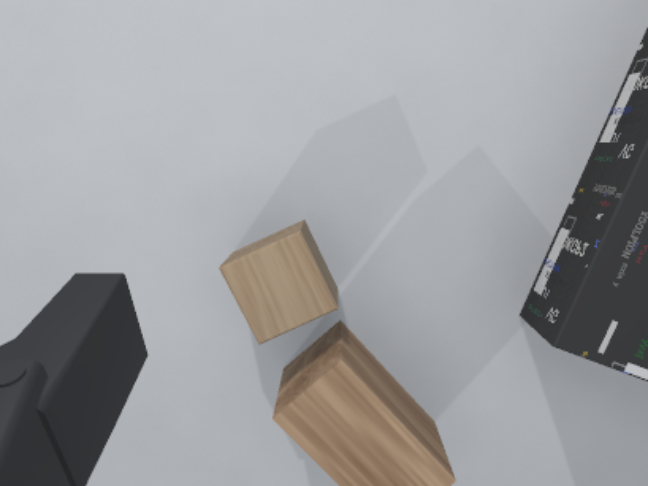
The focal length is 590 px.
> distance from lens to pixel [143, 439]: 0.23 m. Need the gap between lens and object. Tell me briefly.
Along the camera's viewing axis, pixel [143, 439] is 0.23 m out.
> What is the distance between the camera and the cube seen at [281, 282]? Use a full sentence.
The range from the camera to the cube seen at [281, 282] is 0.19 m.
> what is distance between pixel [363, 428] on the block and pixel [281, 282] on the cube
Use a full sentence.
The segment joining pixel [363, 428] on the block and pixel [281, 282] on the cube has a length of 0.052 m.
